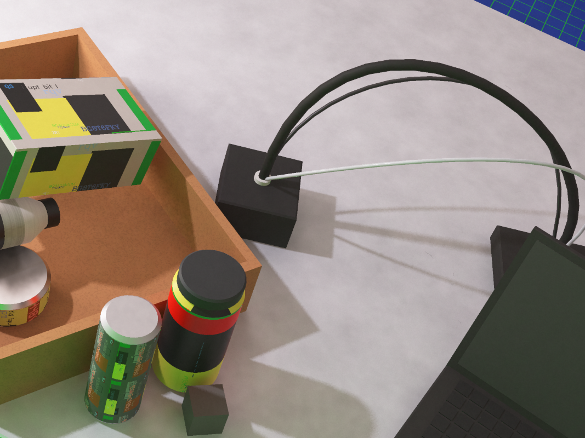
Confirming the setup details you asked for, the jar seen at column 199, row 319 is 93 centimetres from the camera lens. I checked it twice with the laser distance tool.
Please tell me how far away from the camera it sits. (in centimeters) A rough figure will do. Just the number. 93
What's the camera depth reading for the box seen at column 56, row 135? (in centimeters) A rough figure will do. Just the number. 101
